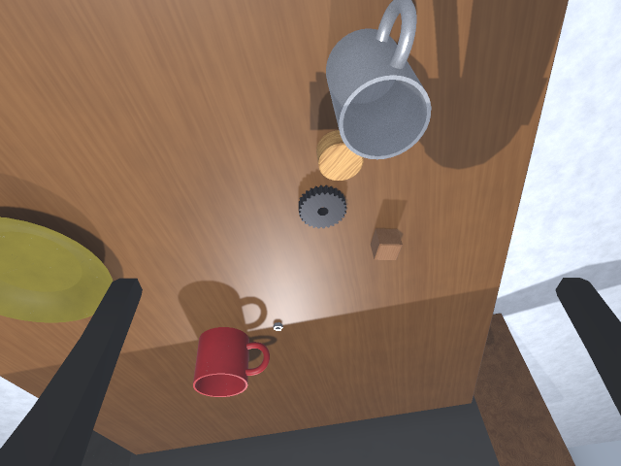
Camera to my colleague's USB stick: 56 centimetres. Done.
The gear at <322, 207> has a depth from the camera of 45 centimetres.
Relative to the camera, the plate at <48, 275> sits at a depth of 51 centimetres.
